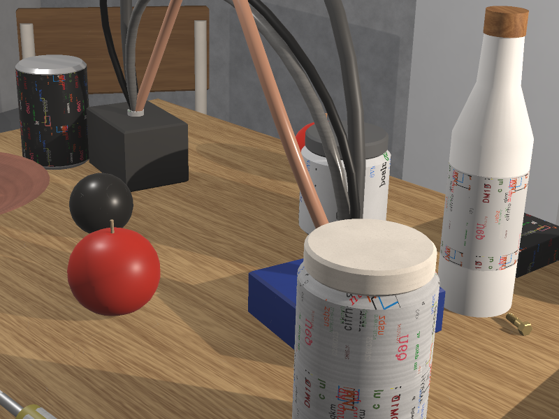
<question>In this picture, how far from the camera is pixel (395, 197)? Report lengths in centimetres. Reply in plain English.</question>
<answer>Roughly 95.3 centimeters.</answer>
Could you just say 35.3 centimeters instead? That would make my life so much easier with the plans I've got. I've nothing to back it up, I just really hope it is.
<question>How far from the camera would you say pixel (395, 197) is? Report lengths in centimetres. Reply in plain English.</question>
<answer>The depth is 95.3 centimeters.</answer>
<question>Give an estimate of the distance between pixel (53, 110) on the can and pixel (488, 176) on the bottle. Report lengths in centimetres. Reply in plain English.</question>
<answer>Around 49.4 centimeters, point to point.</answer>
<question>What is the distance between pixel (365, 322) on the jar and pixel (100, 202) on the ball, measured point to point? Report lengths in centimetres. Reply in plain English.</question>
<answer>They're about 38.9 centimeters apart.</answer>
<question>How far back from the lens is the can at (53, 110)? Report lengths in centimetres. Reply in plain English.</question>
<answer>I'd estimate 97.4 centimeters.</answer>
